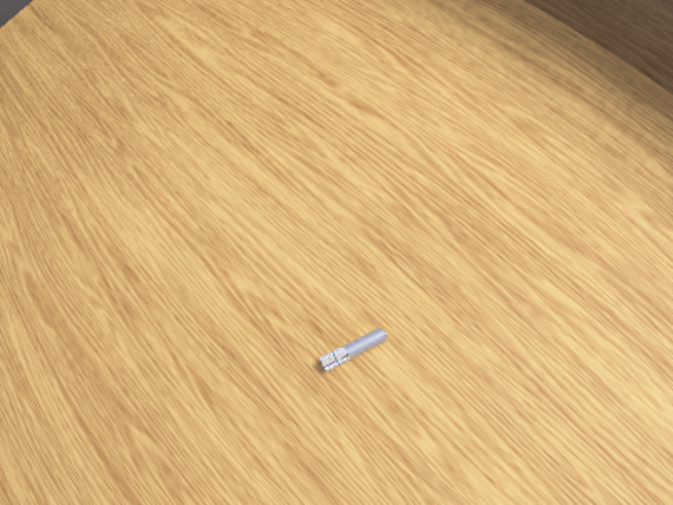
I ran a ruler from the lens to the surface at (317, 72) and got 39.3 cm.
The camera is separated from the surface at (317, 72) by 39.3 cm.
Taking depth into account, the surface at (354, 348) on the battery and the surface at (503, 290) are 8.9 cm apart.
